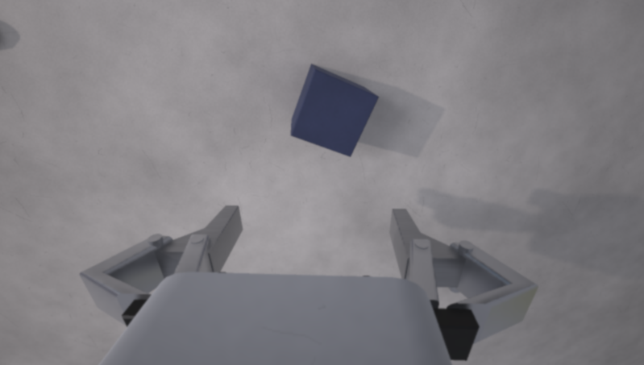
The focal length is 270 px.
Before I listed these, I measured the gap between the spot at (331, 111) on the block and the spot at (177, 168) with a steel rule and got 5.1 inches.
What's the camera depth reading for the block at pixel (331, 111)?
6.3 inches.
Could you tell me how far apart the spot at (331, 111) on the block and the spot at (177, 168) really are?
I'll go with the given 5.1 inches.
